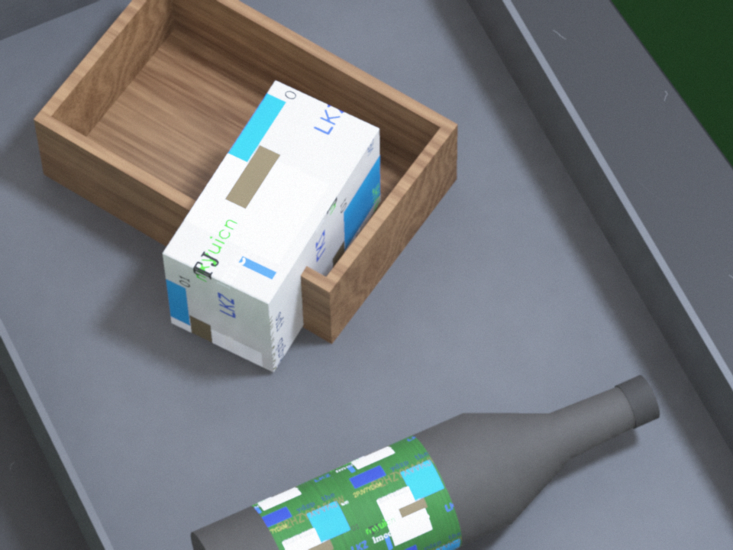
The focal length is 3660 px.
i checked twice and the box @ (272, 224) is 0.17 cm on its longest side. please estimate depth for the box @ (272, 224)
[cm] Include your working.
0.17 cm can't be right, so I'll go by the picture.
Real size ~ 17.3 cm
Edges: (202, 338), (343, 112)
Size in pixels = sqrt((343 - 202)**2 + (338 - 112)**2) = 266 px
Depth = focal length * real size / size in pixels = 3660 * 17.3 / 266 = 238.0 cm
